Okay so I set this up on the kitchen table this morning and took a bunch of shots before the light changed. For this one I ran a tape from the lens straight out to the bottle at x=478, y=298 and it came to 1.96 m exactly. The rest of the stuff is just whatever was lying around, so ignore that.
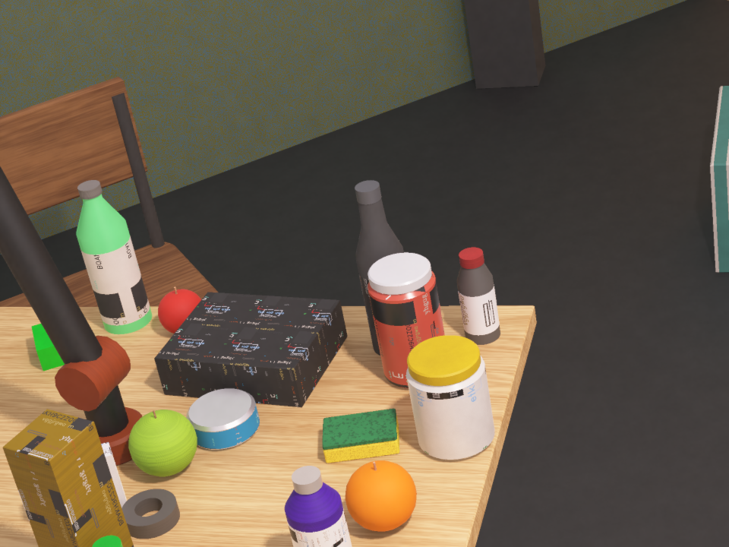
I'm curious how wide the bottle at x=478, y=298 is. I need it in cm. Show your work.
Depth ~ 196.0 cm (as stated)
Opposite edges: (460, 298), (494, 293)
Span in pixels = sqrt((494 - 460)**2 + (298 - 293)**2) = 34 px
Focal length ~ 1480 px
Actual span = depth * span in pixels / focal length = 196.0 * 34 / 1480 = 4.5 cm
